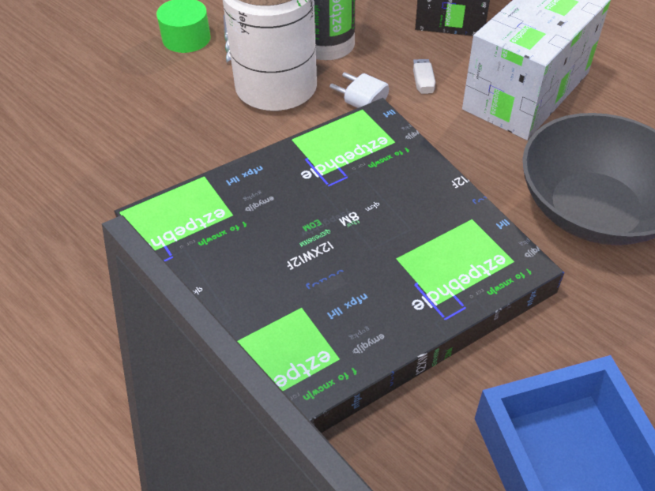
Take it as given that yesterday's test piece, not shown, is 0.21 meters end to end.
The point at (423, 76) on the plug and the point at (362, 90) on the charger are 0.06 meters apart.
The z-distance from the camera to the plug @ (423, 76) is 0.66 meters.
